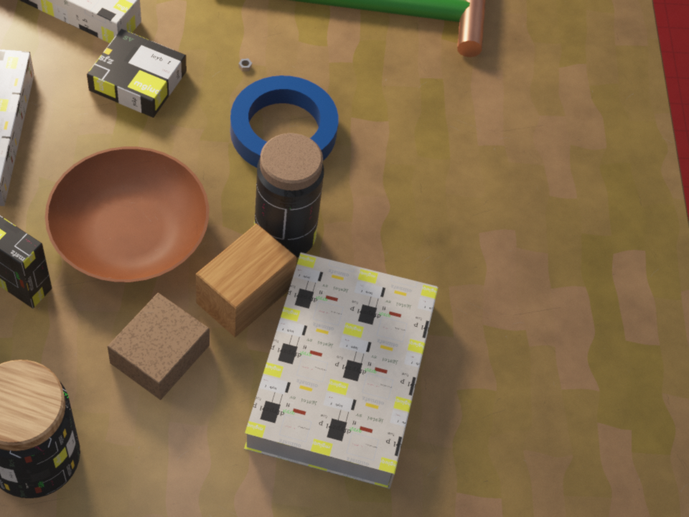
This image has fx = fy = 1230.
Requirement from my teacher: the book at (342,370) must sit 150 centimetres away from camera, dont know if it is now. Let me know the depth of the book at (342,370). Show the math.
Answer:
Real span ≈ 20.0 cm
Endpoints: (315, 468), (365, 268)
Span in pixels = sqrt((365 - 315)^2 + (468 - 268)^2) = 206 px
Distance = focal length * real span / span in pixels = 1230 * 20.0 / 206 = 119.4 cm
